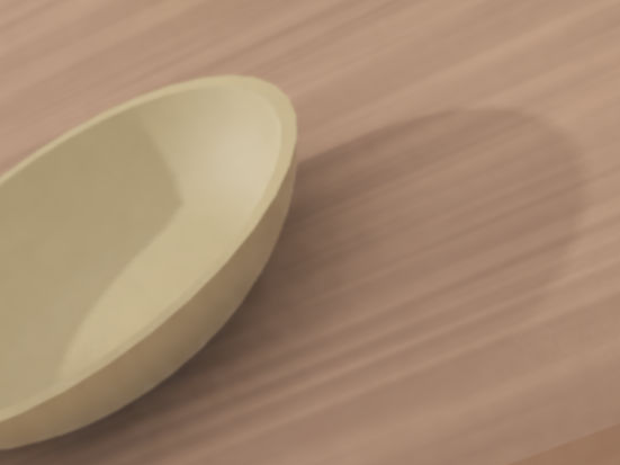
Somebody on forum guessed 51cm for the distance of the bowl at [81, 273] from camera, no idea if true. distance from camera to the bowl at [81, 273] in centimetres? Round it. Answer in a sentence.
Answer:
I'd estimate 39cm.
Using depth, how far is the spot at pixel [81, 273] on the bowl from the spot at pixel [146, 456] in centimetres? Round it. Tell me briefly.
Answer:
Just about 6cm.
